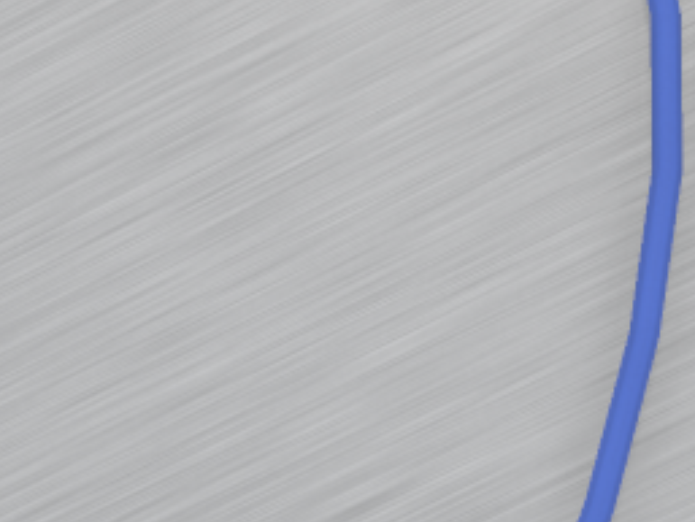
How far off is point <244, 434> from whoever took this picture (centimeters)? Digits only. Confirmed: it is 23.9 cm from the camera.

23.9

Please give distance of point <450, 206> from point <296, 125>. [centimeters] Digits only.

2.6

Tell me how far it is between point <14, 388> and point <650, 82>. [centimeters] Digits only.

10.4

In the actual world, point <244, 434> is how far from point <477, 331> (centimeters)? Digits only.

3.7

